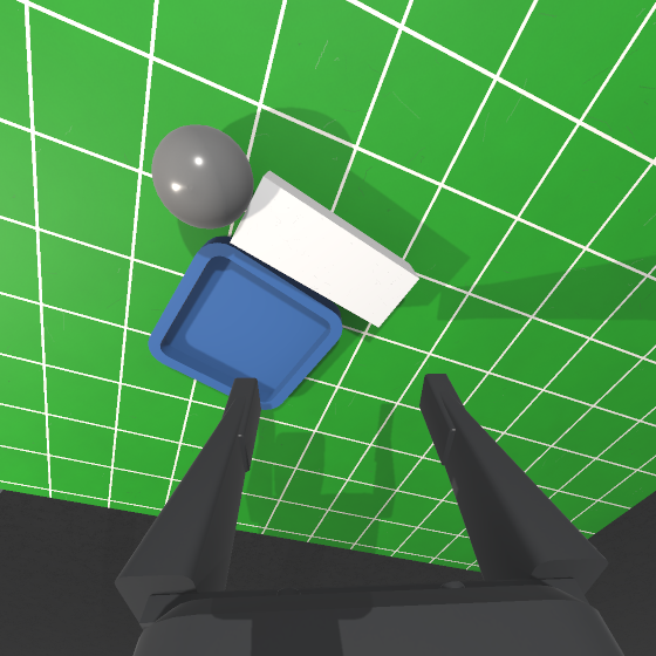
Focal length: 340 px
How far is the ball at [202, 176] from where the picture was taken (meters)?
roughly 0.134 metres
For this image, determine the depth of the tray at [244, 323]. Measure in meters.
roughly 0.214 metres
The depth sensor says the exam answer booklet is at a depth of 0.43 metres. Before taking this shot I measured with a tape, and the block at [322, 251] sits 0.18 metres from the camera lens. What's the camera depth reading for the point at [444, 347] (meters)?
roughly 0.243 metres
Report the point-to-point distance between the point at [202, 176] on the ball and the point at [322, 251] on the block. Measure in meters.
roughly 0.067 metres
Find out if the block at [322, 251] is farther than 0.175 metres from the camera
yep
